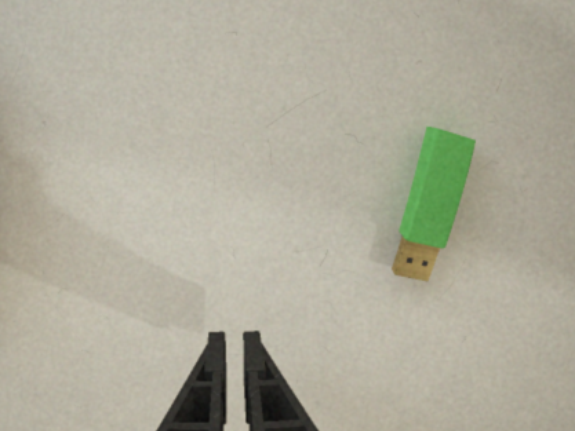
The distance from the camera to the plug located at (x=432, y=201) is 0.108 metres.
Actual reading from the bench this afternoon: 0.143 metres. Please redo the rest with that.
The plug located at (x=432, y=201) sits 0.143 metres from the camera.
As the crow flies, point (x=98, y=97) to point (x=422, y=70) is 0.132 metres.
